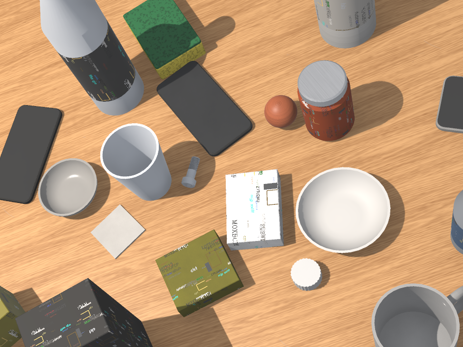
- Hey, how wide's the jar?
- 61 millimetres
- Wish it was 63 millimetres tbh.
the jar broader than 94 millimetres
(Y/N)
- N
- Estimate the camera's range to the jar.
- 897 millimetres
